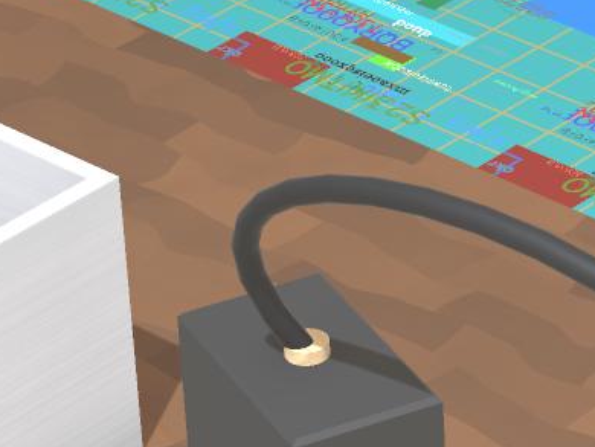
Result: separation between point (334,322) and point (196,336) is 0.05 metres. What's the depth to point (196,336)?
1.57 metres

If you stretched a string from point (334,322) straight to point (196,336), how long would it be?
0.05 metres

